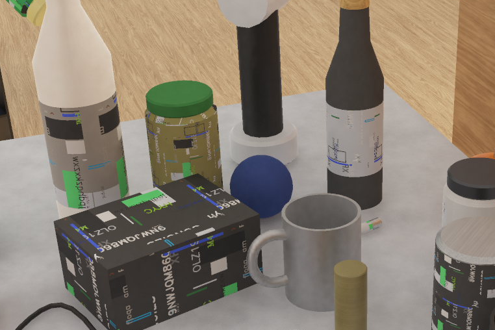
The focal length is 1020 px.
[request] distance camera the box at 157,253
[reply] about 89 cm
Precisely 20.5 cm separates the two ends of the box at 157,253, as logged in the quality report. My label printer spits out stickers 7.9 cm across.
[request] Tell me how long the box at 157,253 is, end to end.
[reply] 20.5 cm
